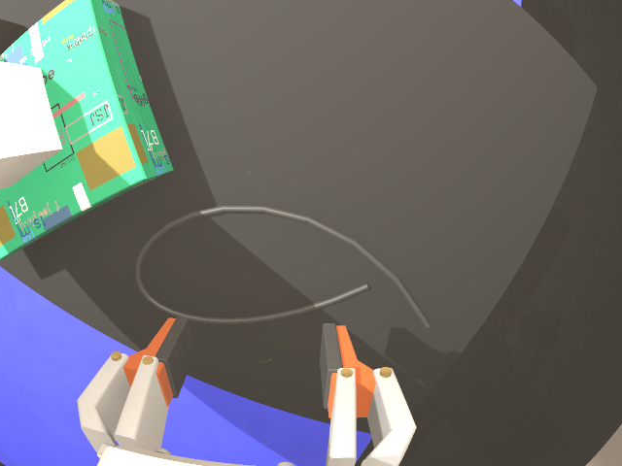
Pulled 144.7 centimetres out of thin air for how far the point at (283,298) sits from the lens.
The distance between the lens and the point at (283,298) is 21.2 centimetres.
